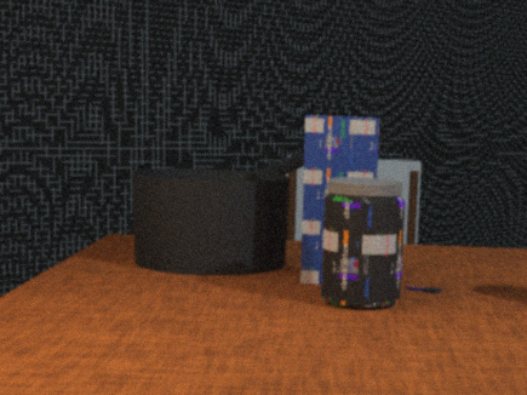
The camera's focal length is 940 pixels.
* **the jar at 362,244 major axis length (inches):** 5
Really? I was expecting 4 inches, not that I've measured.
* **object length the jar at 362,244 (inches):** 5
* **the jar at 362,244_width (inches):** 3
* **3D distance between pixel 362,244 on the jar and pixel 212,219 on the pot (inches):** 10
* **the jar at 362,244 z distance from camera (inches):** 38
